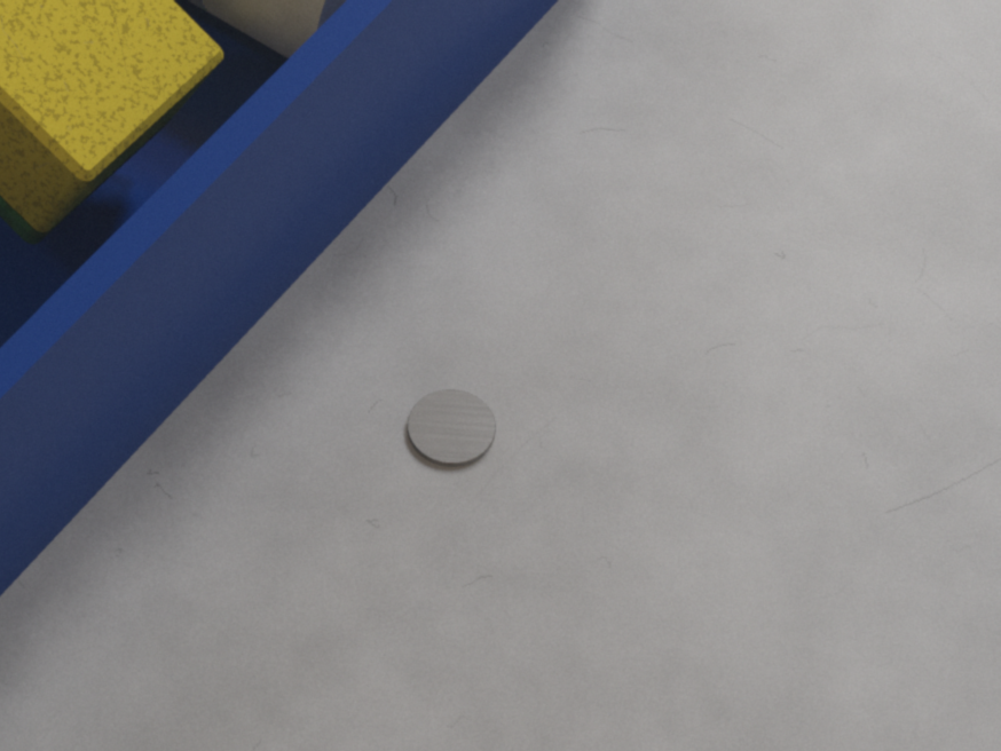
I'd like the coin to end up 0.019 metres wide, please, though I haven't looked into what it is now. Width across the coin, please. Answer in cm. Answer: Roughly 2.3 cm
